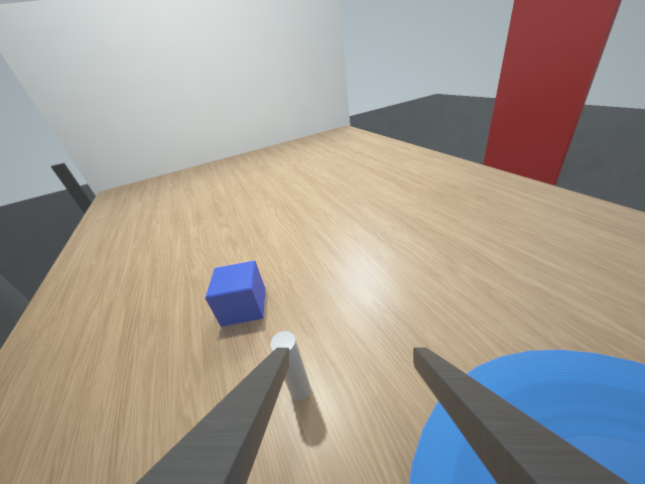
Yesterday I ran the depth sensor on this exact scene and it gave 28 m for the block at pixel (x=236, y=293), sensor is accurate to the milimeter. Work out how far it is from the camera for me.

I think there's been a mix-up: it looks like 27.8 cm, not 28 m.

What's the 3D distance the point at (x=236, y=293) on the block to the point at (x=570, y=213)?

~44.5 cm

